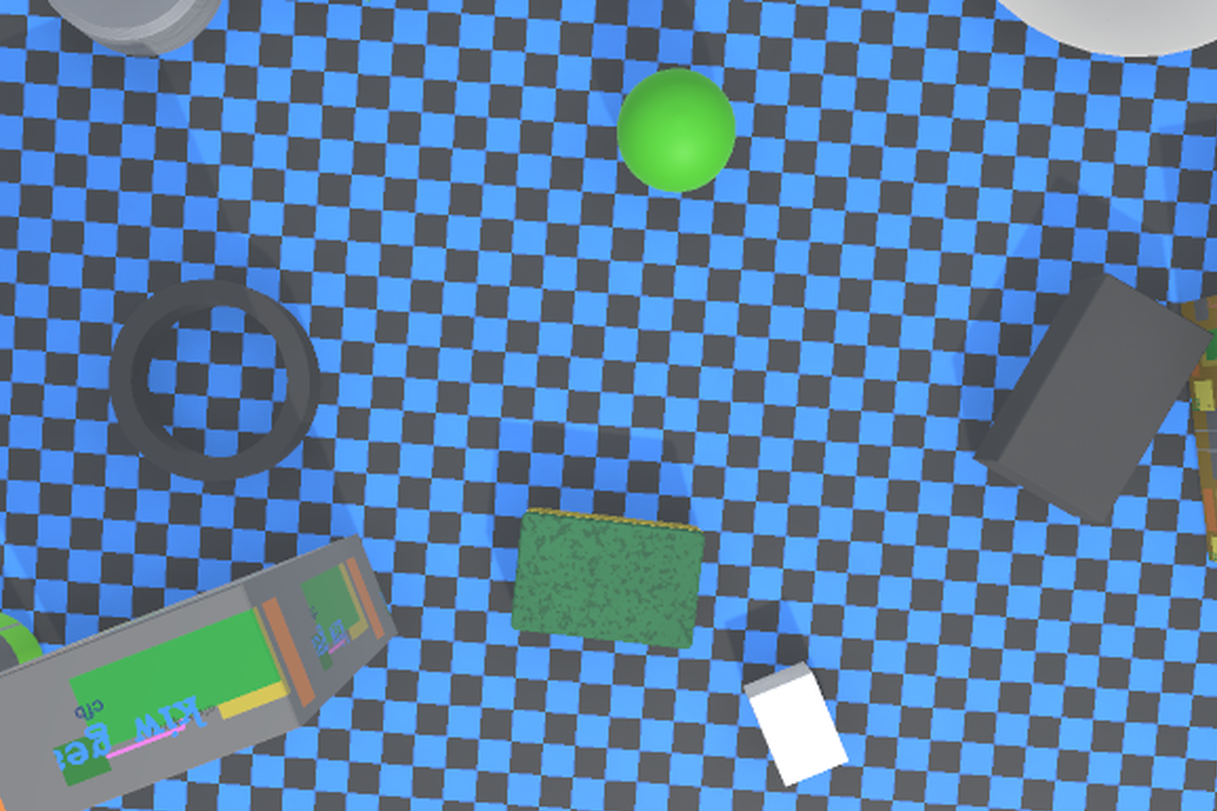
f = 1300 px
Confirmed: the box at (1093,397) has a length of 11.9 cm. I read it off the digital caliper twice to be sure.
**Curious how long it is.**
11.9 cm

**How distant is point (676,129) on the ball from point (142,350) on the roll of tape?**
31.7 cm

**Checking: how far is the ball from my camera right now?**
66.8 cm

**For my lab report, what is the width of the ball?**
6.1 cm

